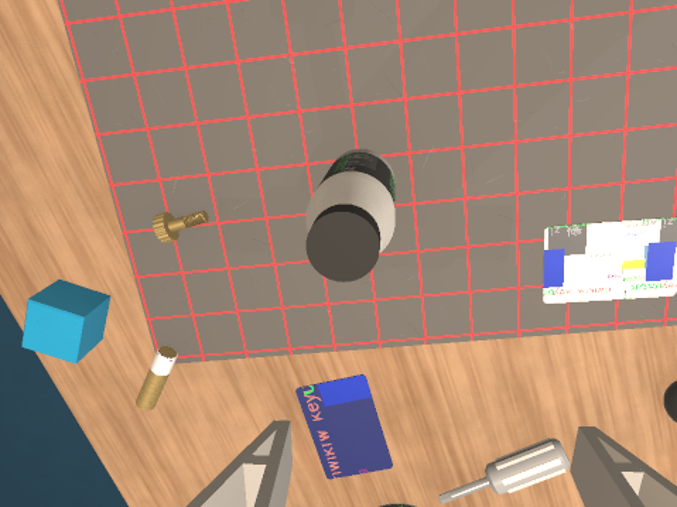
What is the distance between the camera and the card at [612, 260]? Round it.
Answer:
About 0.34 m.
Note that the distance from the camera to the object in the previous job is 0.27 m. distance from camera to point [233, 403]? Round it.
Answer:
About 0.4 m.
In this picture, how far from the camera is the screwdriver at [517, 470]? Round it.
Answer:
About 0.38 m.
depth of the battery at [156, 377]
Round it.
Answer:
About 0.38 m.
